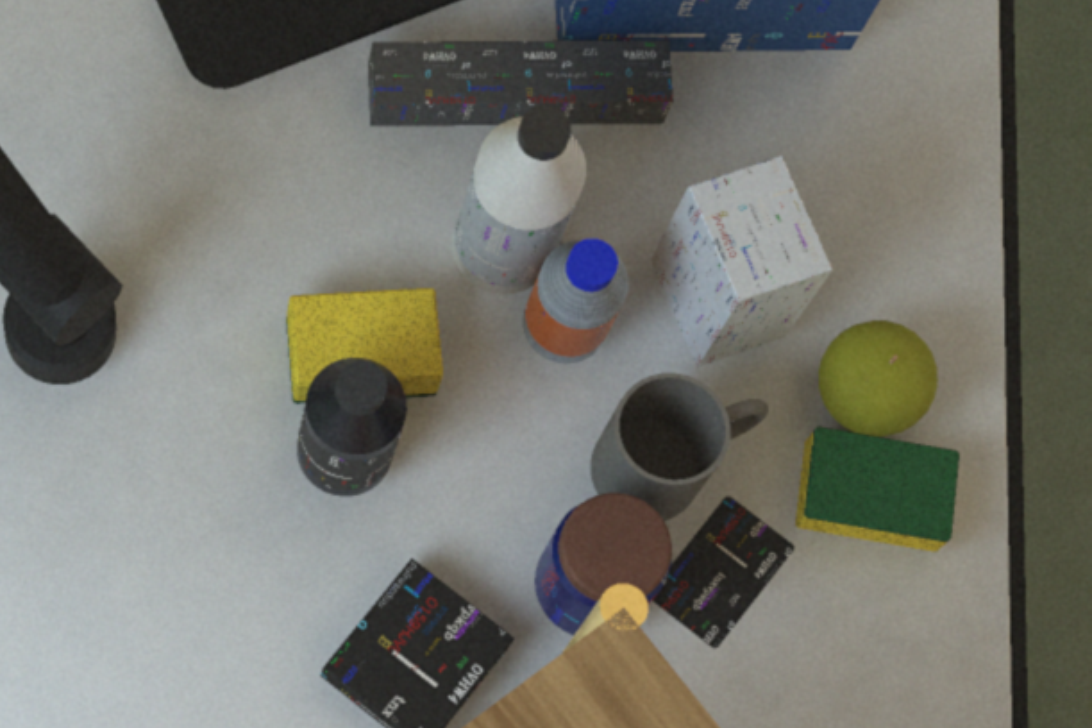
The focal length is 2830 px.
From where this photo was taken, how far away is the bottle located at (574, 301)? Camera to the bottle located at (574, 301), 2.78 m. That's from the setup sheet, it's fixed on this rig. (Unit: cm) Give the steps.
Depth = 278.0 cm (from the question)
There's nothing to calculate: the depth is 278.0 cm.
